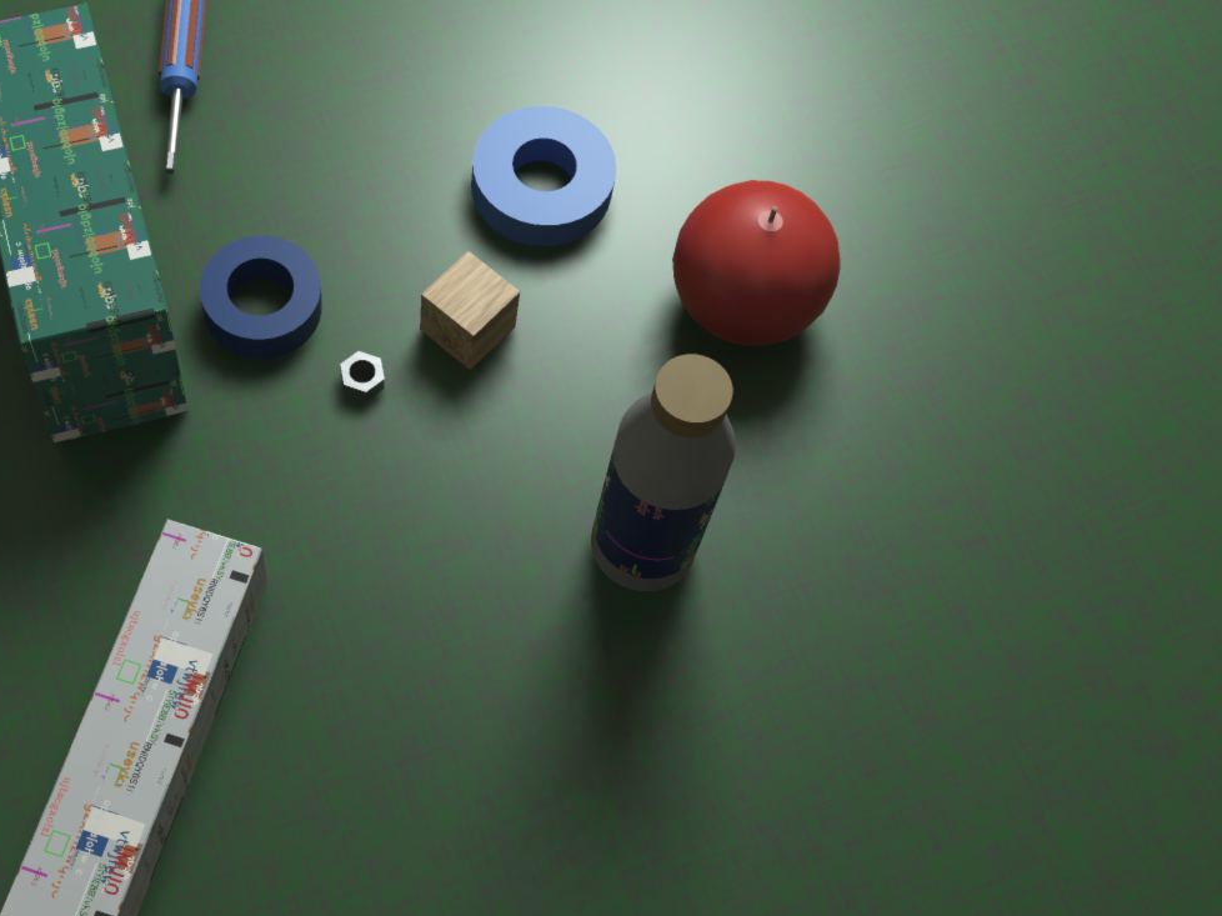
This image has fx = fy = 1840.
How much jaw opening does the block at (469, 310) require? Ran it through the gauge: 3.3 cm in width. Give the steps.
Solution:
Actual span = 3.3 cm, as given
So the width is 3.3 cm.
